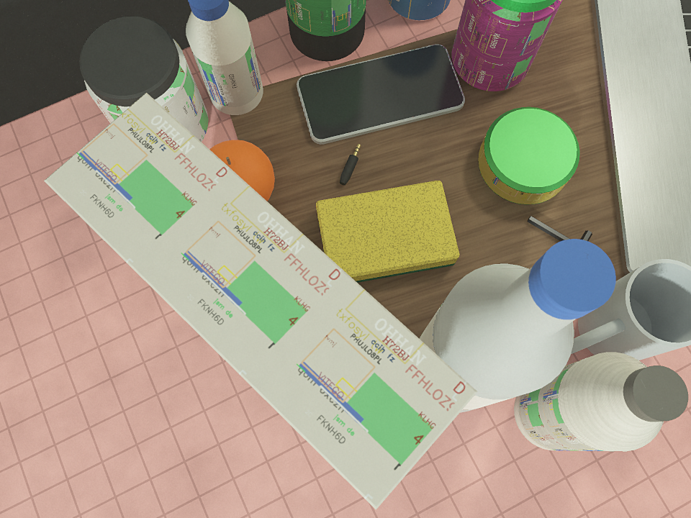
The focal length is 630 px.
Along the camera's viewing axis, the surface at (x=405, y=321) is 55 centimetres out.
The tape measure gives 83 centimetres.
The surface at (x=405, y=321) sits 83 centimetres from the camera.
